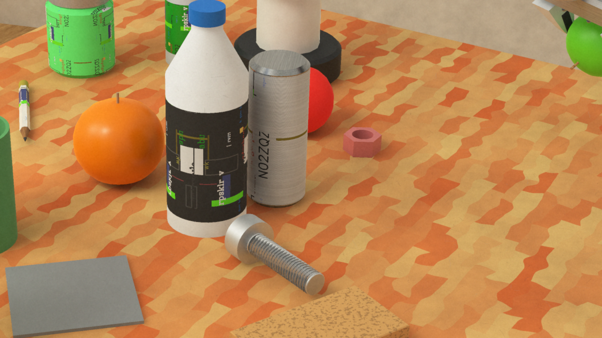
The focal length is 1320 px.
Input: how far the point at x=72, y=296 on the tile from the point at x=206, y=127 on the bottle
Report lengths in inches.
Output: 6.9 in
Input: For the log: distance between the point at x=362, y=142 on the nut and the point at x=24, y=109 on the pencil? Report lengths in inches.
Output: 13.5 in
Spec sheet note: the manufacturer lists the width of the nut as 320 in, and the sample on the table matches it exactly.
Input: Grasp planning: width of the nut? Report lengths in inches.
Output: About 1.4 in, going by the photo. Is 320 in a typo?
